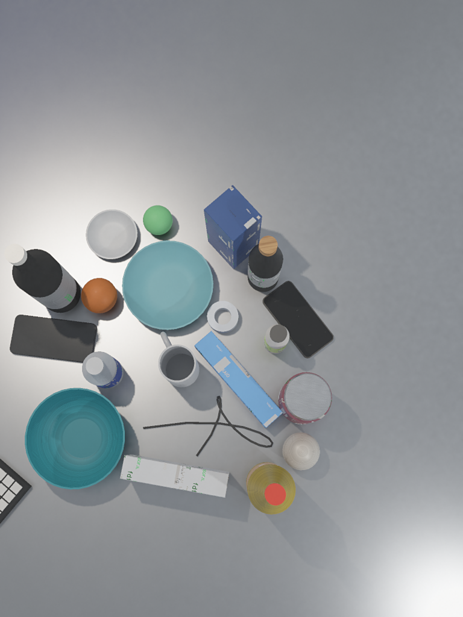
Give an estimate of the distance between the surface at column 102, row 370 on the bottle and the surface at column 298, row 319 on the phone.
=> 37.9 cm.
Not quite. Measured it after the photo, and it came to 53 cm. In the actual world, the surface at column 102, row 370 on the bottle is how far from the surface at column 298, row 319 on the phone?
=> 53 cm.
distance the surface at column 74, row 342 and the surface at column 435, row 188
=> 106.3 cm.
